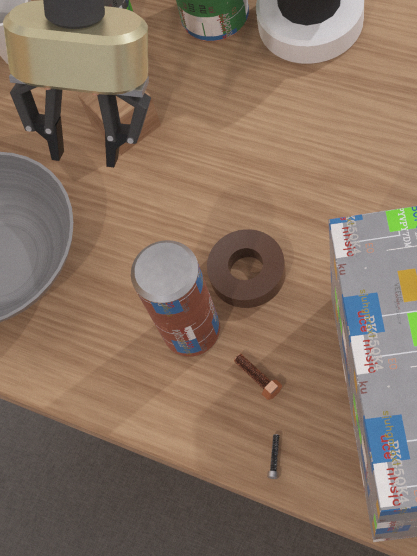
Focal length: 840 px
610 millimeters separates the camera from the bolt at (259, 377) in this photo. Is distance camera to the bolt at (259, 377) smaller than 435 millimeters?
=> no
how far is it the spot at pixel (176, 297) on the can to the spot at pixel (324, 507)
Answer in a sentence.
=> I get 181 millimeters.
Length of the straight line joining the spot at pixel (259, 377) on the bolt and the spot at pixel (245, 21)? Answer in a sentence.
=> It comes to 333 millimeters.
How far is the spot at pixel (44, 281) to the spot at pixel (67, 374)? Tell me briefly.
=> 77 millimeters
